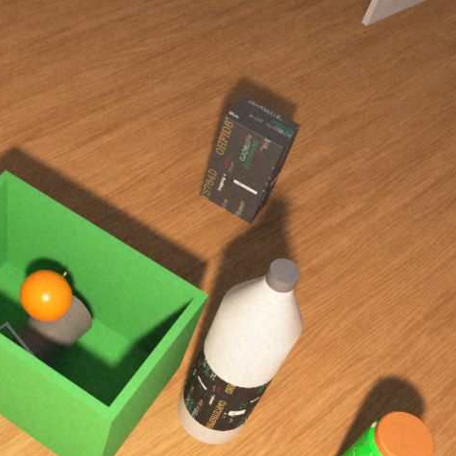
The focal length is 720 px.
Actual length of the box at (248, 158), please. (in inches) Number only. 6.8
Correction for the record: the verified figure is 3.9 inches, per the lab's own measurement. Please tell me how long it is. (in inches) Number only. 3.9
